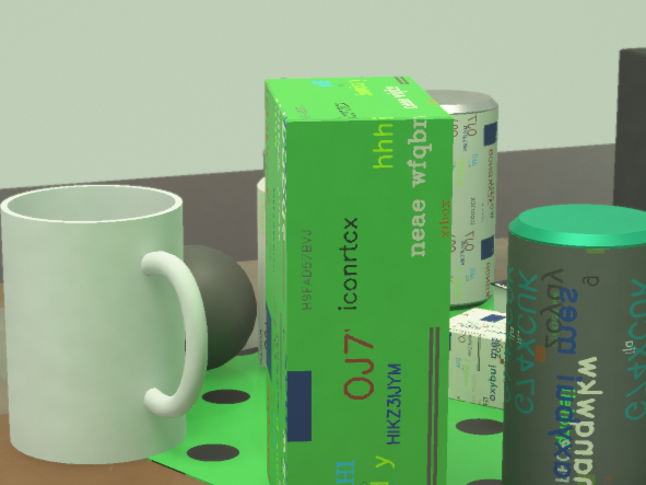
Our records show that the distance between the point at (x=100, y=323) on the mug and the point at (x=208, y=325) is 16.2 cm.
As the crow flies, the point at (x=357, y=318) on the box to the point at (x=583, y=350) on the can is 13.7 cm.
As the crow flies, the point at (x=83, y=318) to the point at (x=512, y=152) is 659.3 cm.
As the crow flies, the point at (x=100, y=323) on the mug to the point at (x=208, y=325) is 16.2 cm.
